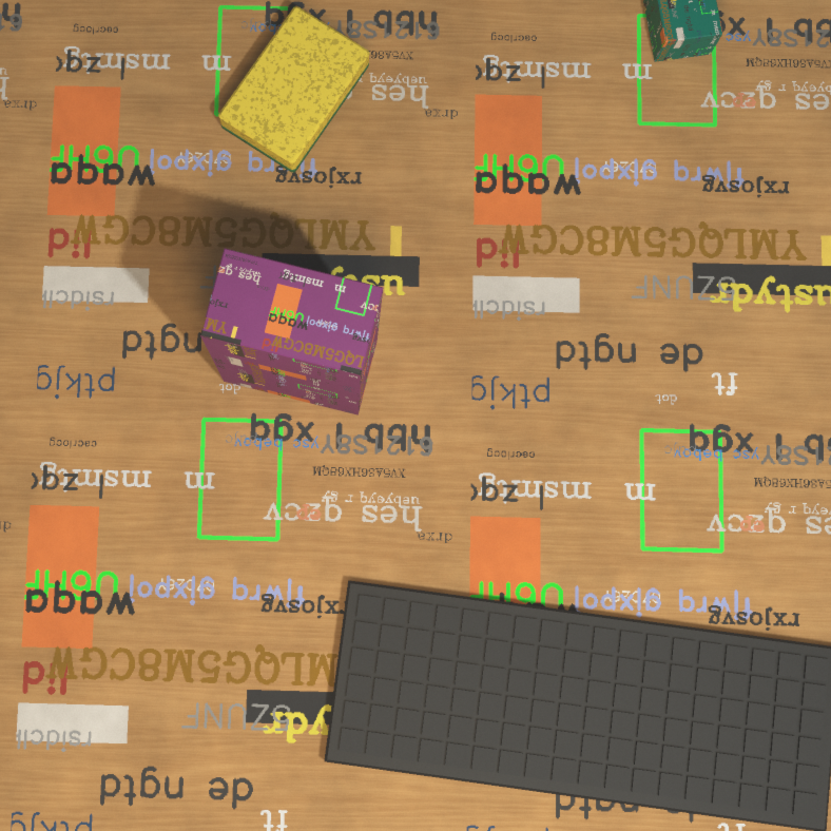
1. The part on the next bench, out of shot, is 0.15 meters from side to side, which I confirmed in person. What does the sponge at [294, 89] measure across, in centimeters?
That'd be about 7.3cm.
